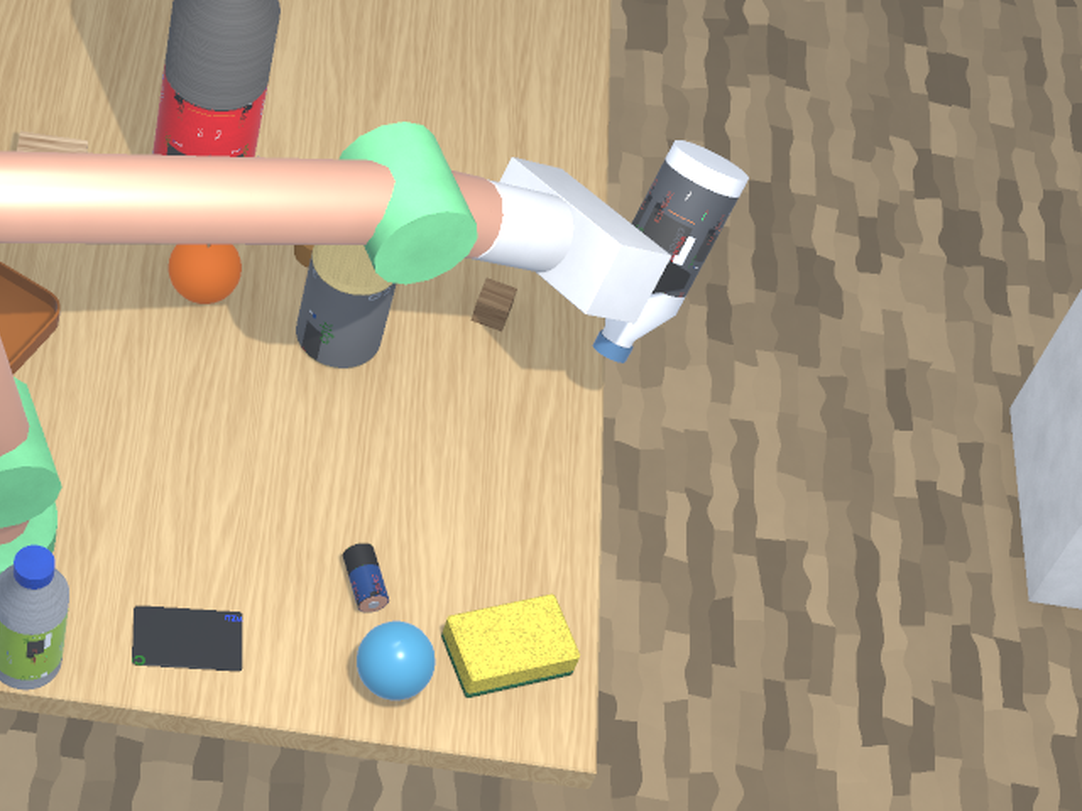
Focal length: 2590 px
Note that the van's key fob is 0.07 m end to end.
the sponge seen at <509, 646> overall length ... 0.1 m
